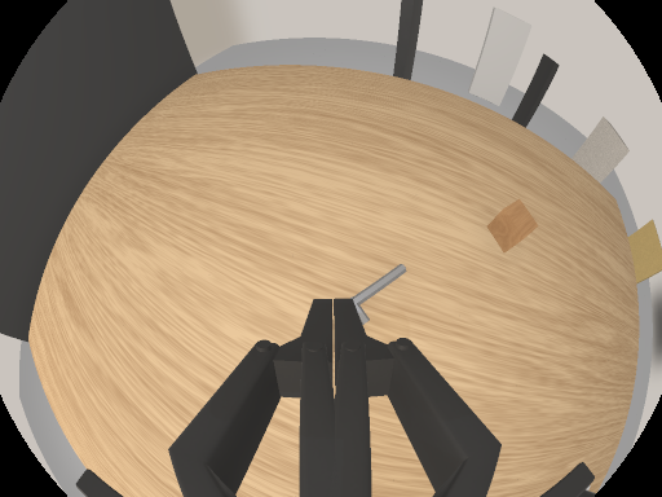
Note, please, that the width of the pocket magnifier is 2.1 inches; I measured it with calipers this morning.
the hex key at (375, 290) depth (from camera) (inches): 7.4
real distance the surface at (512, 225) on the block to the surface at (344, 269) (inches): 7.1
